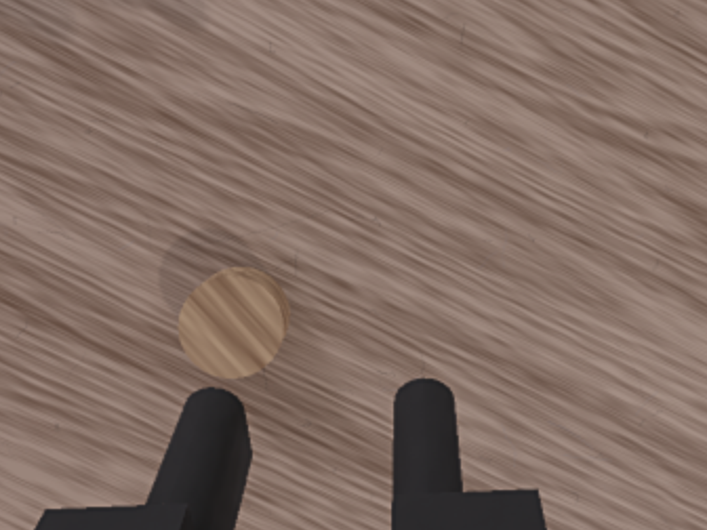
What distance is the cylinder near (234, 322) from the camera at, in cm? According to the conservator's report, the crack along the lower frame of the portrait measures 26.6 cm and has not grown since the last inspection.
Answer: approximately 28.9 cm
